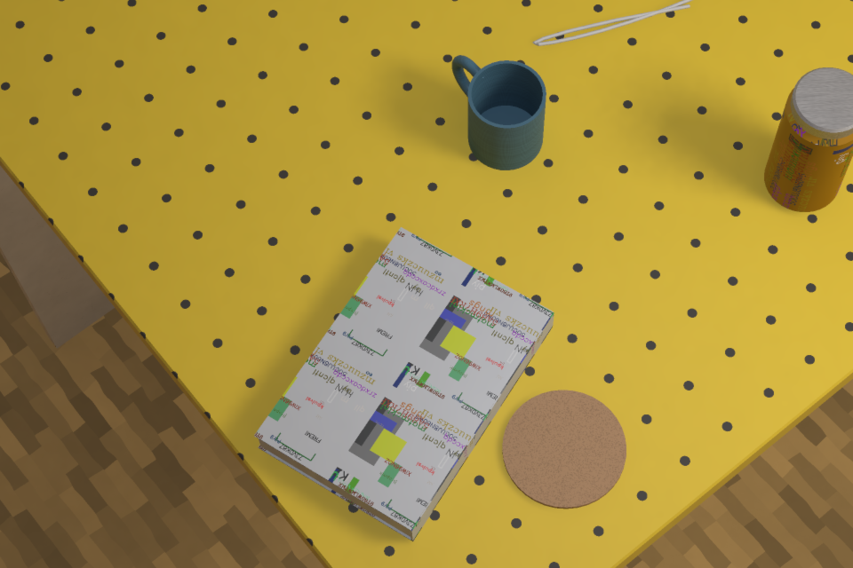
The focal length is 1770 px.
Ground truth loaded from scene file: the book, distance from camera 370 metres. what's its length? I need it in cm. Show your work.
370 metres can't be right, so I'll go by the picture.
Distance ≈ 146.4 cm
Edge pixels: (331, 492), (476, 269)
Span in pixels = √((476 - 331)² + (492 - 269)²) = 266 px
Real span = distance × span in pixels / focal length = 146.4 × 266 / 1770 = 22.0 cm
